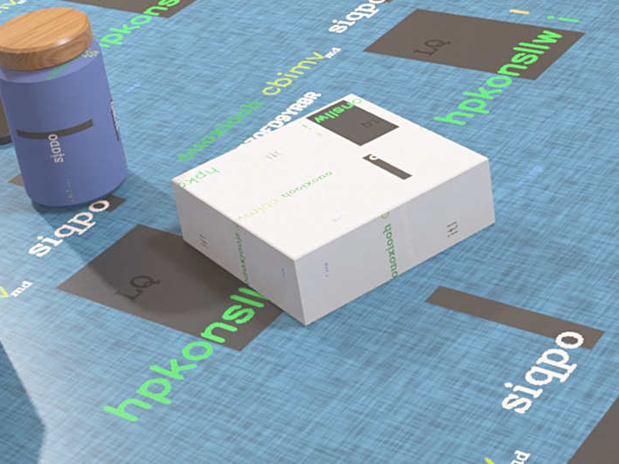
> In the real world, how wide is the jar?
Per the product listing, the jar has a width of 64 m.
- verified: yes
I think there's been a mix-up: it looks like 64 millimeters, not 64 m.
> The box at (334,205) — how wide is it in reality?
147 millimeters
